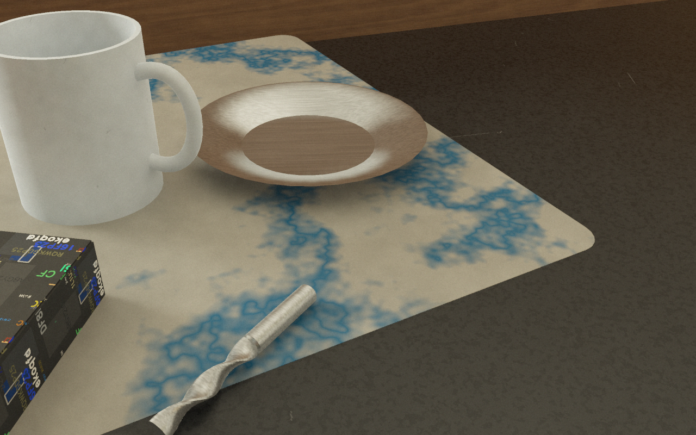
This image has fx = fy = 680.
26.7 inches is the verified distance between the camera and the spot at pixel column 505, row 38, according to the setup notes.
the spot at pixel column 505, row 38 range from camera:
26.7 inches
